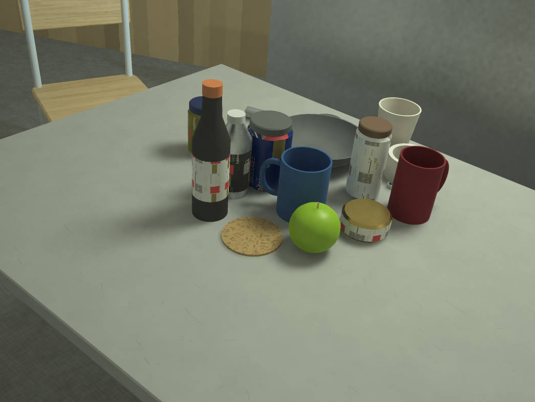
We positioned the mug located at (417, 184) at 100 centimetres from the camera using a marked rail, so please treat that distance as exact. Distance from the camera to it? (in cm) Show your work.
Depth: about 100.0 cm (from the question)
No estimate is needed, so the answer is 100.0 cm.
